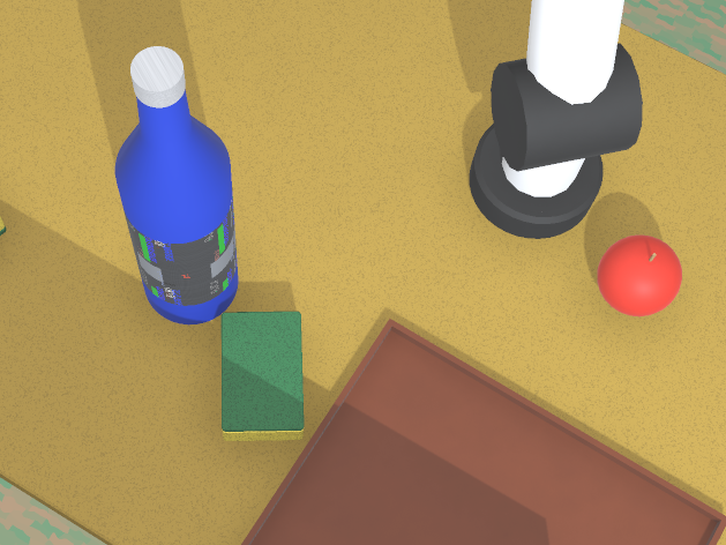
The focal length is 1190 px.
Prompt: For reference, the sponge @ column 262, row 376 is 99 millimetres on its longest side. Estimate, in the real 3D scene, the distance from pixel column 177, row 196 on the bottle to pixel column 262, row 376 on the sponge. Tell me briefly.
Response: 190 millimetres

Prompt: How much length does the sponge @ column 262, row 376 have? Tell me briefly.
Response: It's 99 millimetres long.

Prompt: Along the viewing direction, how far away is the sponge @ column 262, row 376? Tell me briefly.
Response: That's 896 millimetres.

